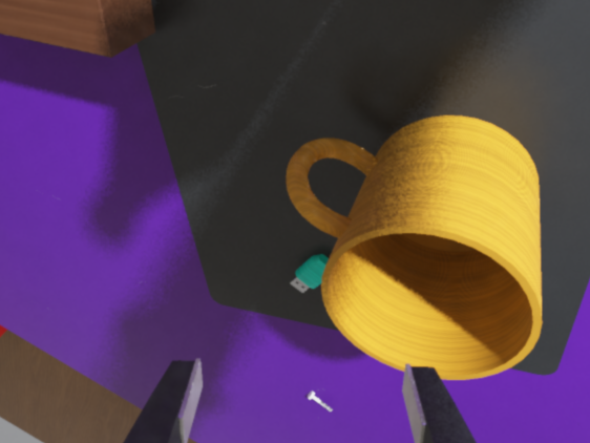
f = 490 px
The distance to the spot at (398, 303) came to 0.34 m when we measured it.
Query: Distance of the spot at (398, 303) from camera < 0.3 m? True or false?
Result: False
